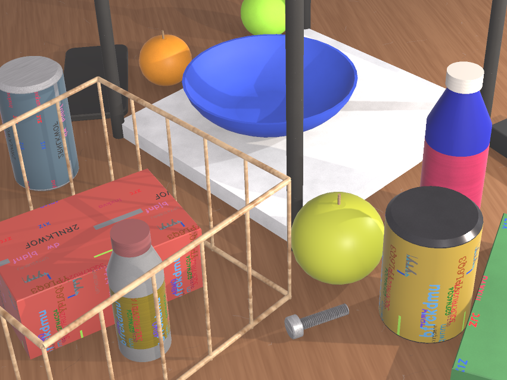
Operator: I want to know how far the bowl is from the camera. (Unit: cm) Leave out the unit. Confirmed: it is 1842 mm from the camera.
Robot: 184.2
